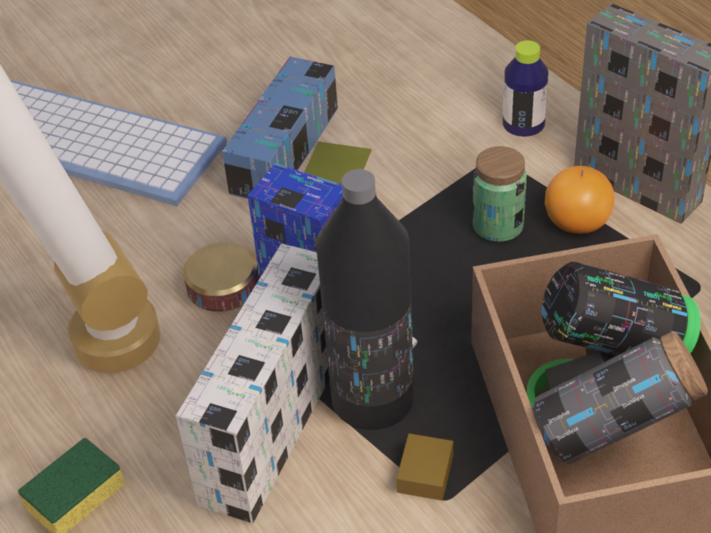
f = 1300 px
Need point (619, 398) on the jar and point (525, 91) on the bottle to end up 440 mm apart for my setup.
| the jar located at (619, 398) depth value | 1169 mm |
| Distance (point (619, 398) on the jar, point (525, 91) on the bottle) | 565 mm |
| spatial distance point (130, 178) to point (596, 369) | 696 mm |
